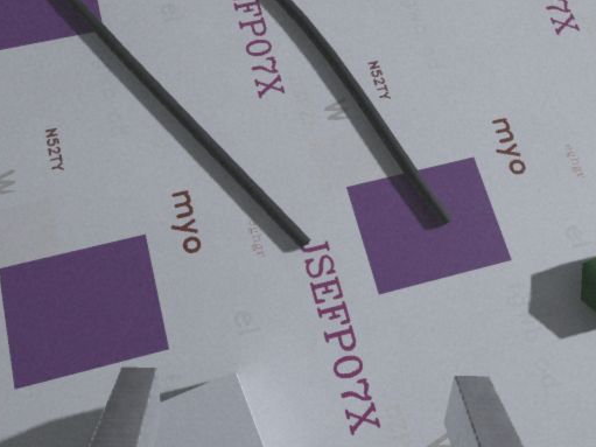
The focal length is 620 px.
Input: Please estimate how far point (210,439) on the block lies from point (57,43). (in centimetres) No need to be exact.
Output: about 22 cm
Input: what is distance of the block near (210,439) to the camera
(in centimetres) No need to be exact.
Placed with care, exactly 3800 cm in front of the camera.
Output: About 23 cm, going by the photo. Is 3800 cm a typo?
